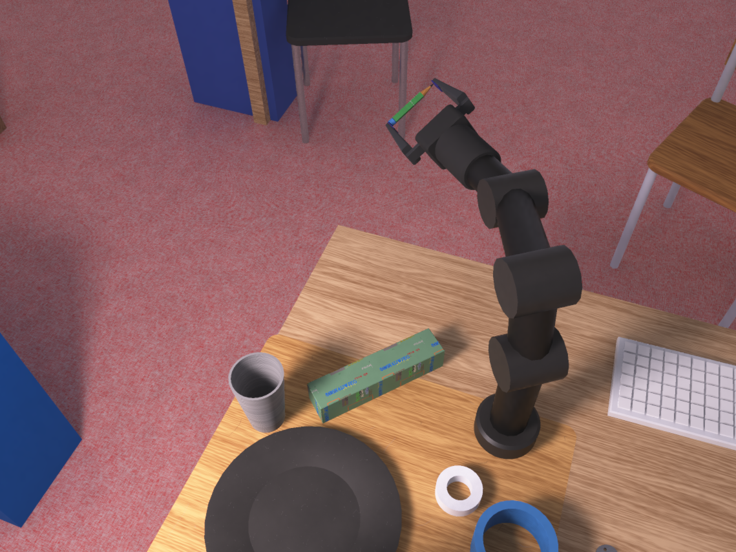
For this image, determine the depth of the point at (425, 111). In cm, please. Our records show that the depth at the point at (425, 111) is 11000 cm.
I think there's been a mix-up: it looks like 280.1 cm, not 11000 cm.
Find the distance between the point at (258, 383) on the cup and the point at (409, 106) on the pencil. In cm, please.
Roughly 47.3 cm
